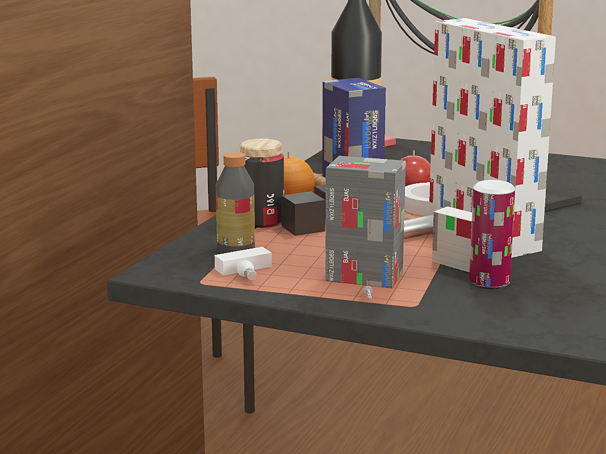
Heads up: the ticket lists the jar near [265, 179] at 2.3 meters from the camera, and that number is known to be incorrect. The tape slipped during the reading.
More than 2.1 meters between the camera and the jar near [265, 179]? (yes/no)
No
